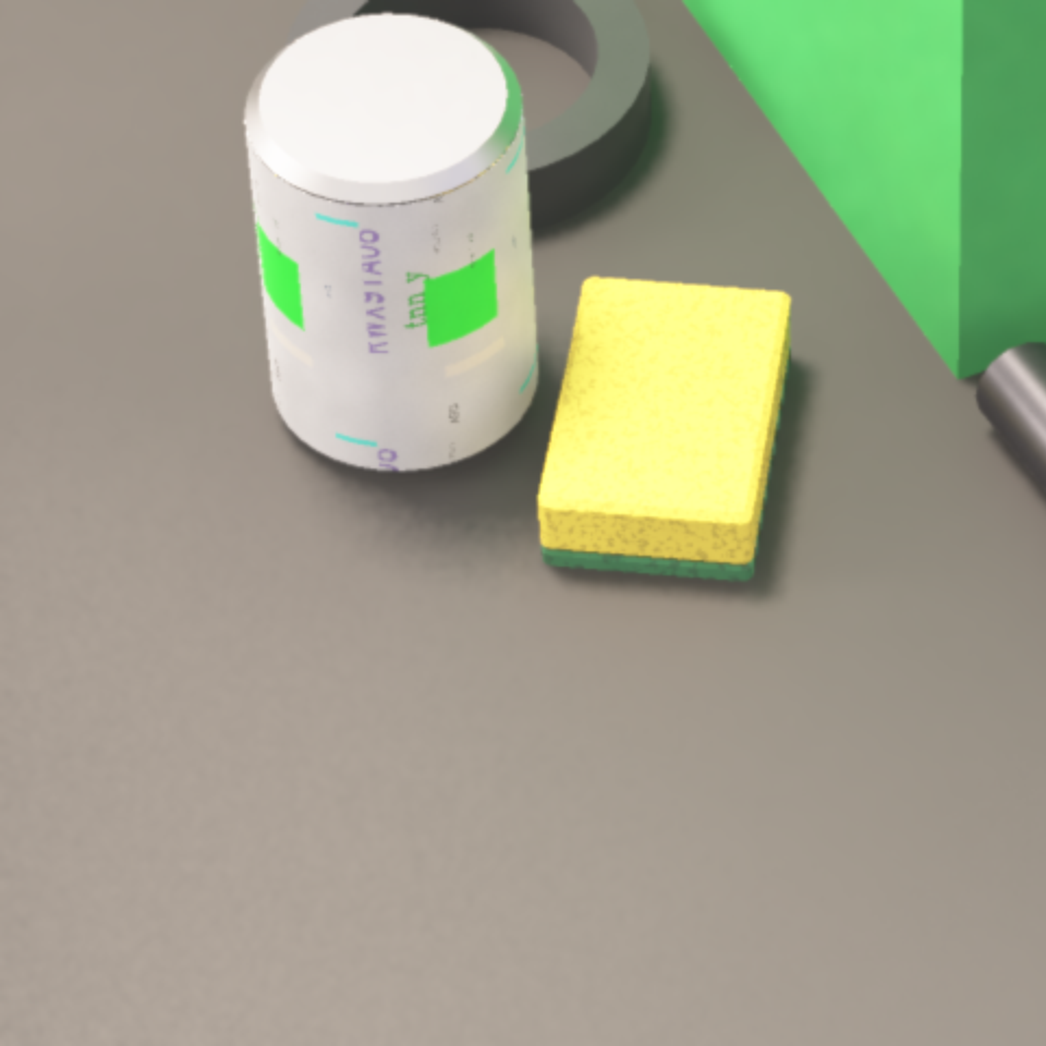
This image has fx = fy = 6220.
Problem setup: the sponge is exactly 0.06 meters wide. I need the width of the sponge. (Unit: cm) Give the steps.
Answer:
Physical span: about 6.0 cm, as given
No estimate is needed, so the answer is 6.0 cm.
